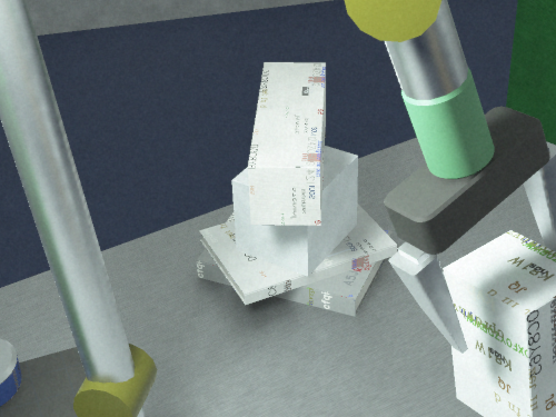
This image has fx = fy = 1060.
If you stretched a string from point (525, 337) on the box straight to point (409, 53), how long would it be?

217 millimeters

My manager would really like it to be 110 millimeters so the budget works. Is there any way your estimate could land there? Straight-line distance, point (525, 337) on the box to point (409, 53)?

217 millimeters

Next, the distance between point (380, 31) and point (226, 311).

609 millimeters

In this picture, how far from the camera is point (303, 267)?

1109 millimeters

